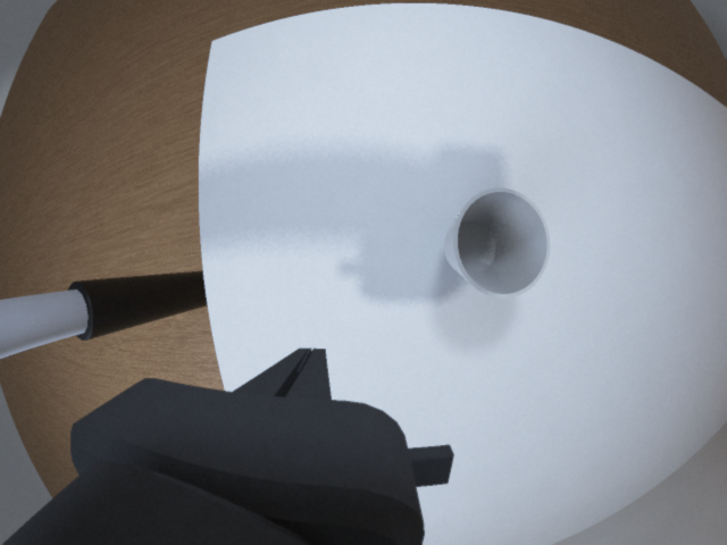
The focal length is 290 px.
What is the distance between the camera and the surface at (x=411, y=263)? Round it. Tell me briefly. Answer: The camera is separated from the surface at (x=411, y=263) by 27 centimeters.
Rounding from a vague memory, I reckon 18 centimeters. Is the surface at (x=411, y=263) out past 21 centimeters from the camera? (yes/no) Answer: yes
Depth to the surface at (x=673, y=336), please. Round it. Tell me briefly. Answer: Measured from the camera, the surface at (x=673, y=336) is 25 centimeters away.
